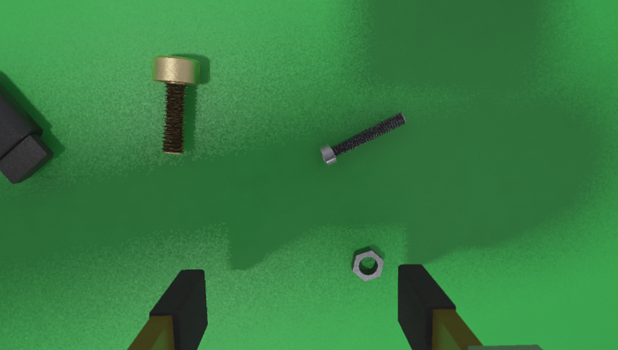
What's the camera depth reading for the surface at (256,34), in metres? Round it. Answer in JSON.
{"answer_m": 0.18}
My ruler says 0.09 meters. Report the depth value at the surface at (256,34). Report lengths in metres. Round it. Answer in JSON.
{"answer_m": 0.09}
